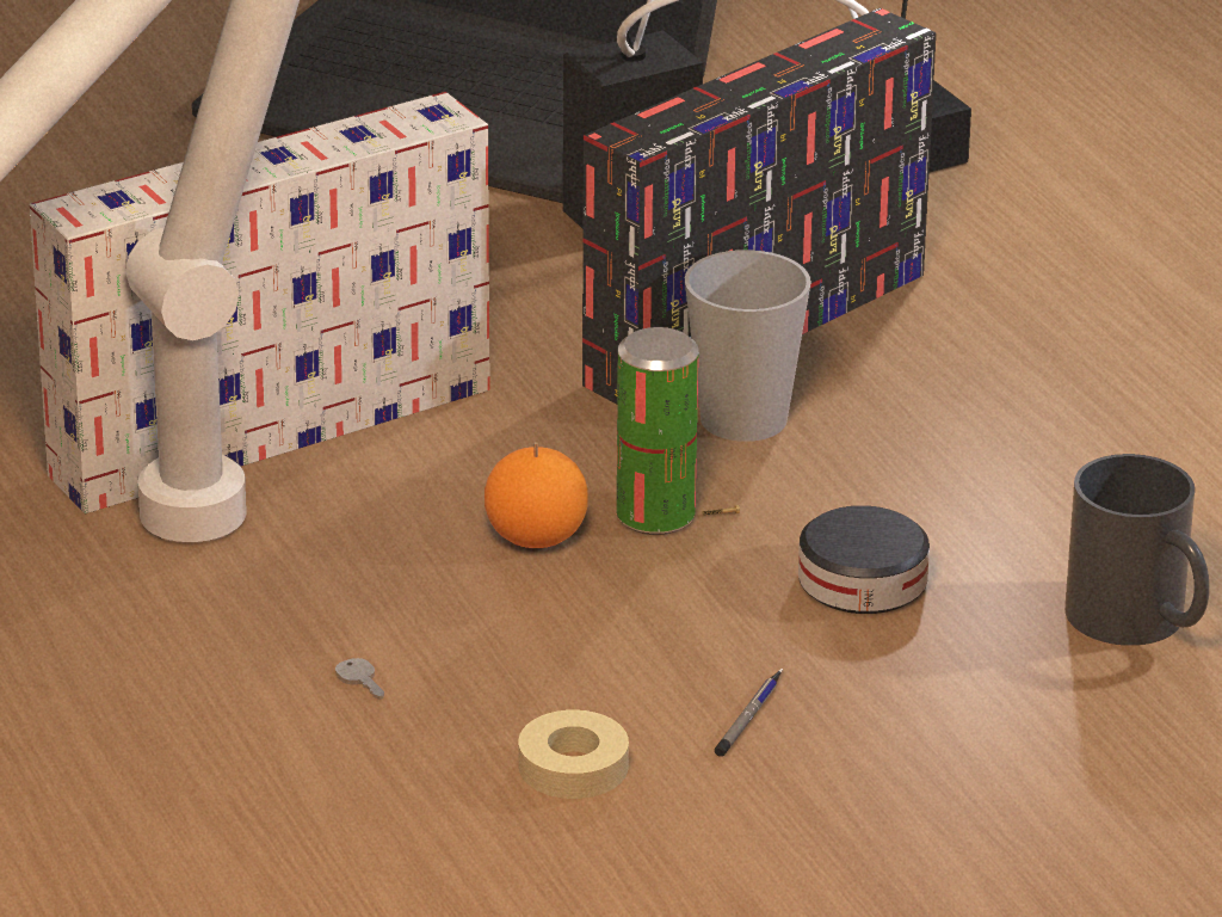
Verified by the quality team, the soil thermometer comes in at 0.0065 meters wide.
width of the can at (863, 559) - 0.08 meters
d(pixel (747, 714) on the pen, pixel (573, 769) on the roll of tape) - 0.13 meters
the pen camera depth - 2.76 meters
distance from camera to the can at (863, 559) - 2.86 meters
